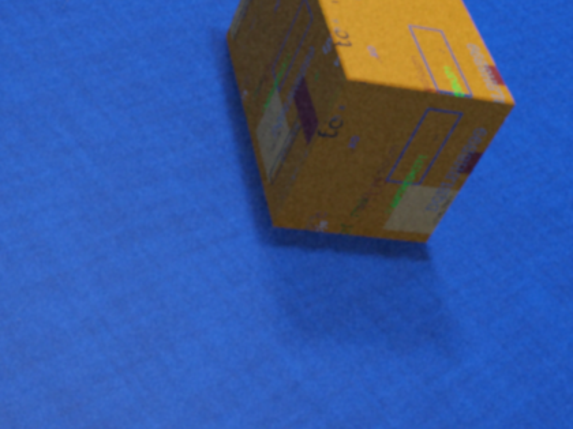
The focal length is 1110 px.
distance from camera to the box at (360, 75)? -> roughly 39.7 centimeters
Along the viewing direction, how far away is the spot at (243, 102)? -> roughly 49.2 centimeters
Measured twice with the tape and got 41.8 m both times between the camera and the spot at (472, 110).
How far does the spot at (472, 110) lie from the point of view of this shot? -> About 41.8 centimeters, going by the photo. Is 41.8 m a typo?
